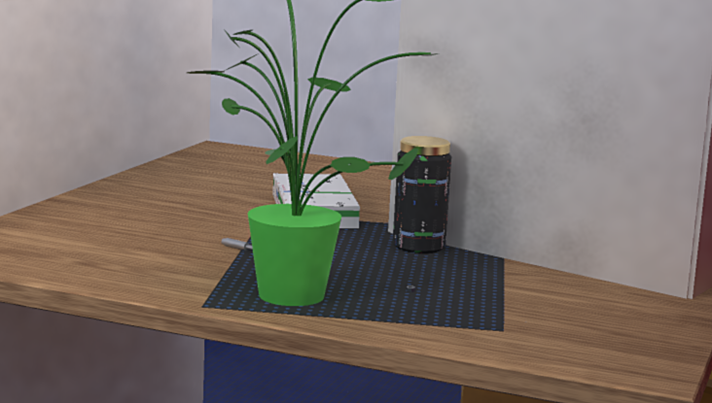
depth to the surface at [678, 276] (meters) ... 1.74
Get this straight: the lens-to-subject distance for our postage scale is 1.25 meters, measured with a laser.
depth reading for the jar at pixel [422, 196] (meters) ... 1.85
